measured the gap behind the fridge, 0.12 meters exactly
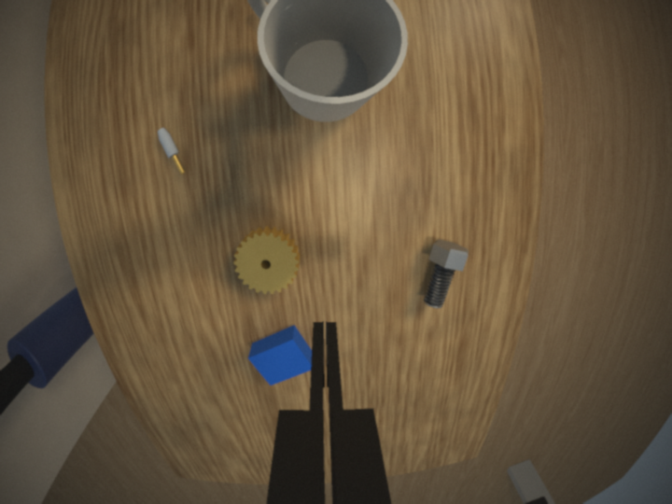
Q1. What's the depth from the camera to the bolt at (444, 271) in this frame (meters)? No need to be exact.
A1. 0.26 meters

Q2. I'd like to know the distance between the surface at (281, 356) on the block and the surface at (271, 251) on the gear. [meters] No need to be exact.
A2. 0.1 meters

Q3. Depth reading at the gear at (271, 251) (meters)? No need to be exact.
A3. 0.24 meters

